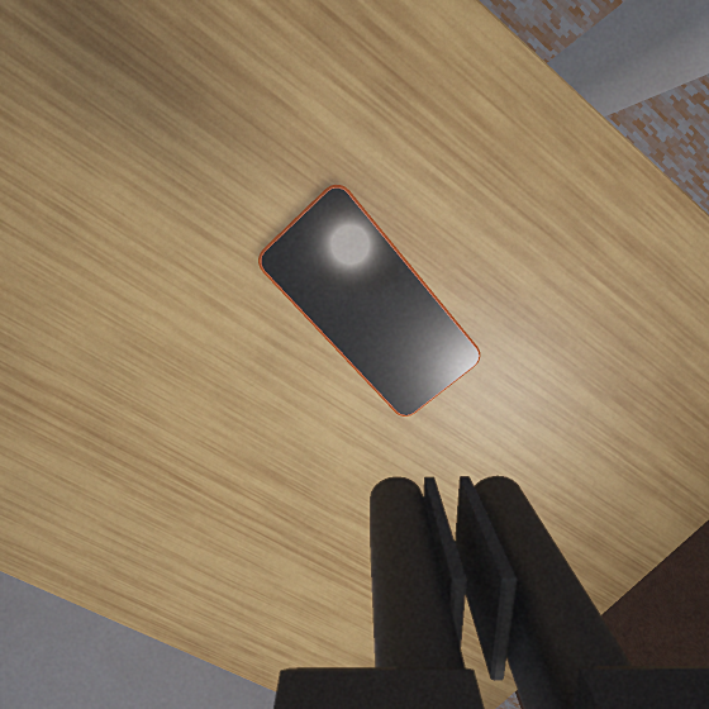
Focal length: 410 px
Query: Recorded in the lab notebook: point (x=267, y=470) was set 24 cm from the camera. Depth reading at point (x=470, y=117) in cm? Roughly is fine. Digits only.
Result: 19
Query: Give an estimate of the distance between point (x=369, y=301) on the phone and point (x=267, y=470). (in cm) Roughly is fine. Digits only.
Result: 12
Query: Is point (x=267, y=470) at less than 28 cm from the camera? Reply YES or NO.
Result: YES
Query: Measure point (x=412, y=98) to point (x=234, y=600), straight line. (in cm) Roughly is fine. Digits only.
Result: 31
